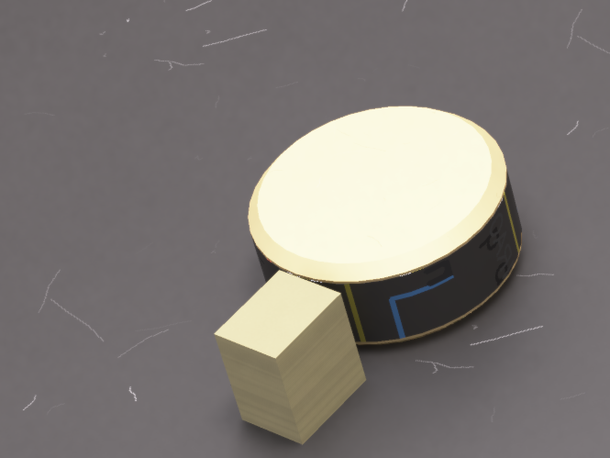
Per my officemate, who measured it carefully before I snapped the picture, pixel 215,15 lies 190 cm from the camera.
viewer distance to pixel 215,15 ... 190 cm.
